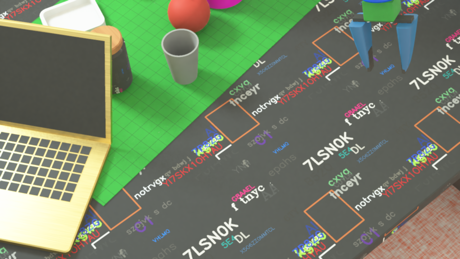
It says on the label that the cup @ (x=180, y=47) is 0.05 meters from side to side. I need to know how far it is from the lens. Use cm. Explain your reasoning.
Physical span ≈ 5.0 cm (from the question)
Endpoints: (165, 56), (198, 56)
Span in pixels = 198 - 165 = 33 px
Focal length ≈ 880 px
Distance from the camera = focal length × physical span / span in pixels = 880 × 5.0 / 33 = 133.3 cm
